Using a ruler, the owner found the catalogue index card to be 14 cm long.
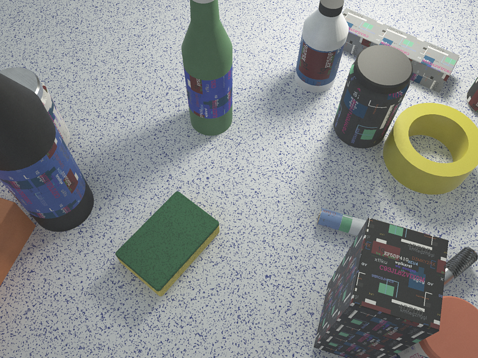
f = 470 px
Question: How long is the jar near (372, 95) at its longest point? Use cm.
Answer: 13.9 cm.

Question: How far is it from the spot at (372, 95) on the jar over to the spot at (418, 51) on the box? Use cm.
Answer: 19.3 cm.

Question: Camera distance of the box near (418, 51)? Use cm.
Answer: 68.6 cm.

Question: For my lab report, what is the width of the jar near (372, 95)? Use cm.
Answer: 7.1 cm.

